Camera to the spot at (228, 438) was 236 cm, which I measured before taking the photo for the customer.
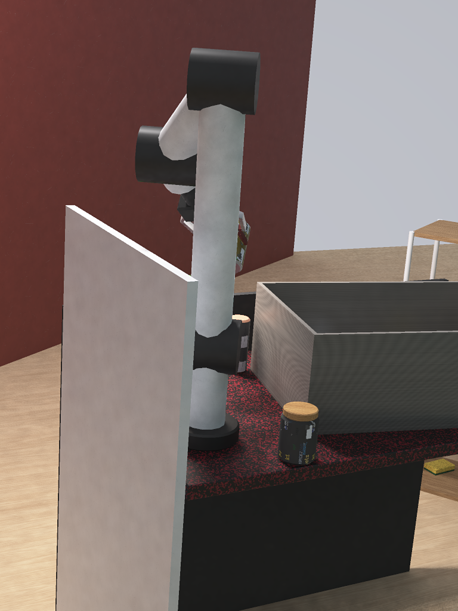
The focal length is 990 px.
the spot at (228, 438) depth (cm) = 236
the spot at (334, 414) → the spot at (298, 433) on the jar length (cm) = 23
